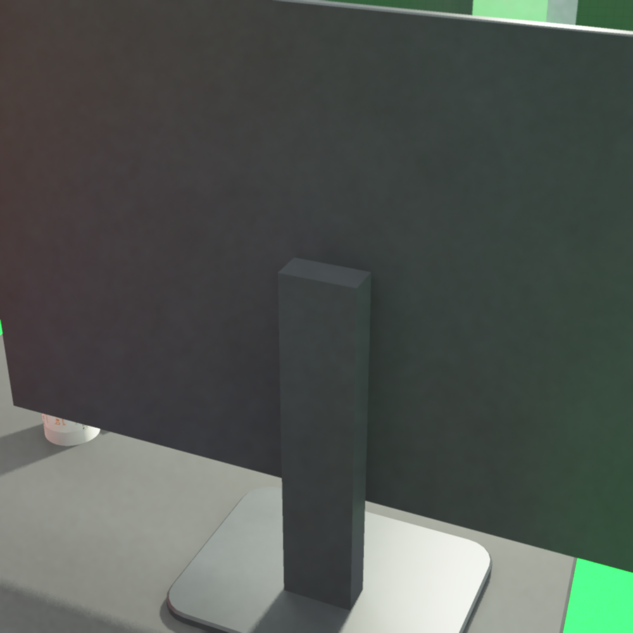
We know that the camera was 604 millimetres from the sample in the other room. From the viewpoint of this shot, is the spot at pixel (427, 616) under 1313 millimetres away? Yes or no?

yes

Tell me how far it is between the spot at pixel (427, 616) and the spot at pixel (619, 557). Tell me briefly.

roughly 158 millimetres

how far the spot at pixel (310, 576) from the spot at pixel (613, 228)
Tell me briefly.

Estimated: 356 millimetres.

